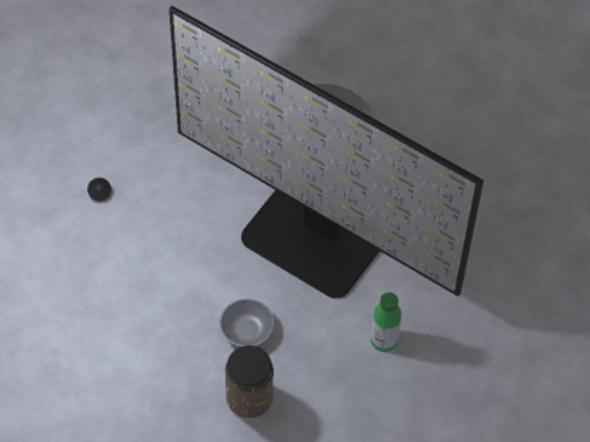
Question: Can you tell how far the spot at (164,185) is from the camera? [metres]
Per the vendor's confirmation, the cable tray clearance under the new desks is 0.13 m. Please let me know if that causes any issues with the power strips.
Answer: It's roughly 3.17 m from the lens.

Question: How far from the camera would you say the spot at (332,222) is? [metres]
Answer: It's about 3.03 m away.

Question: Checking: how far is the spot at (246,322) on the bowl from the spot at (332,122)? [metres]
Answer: It's about 0.43 m.

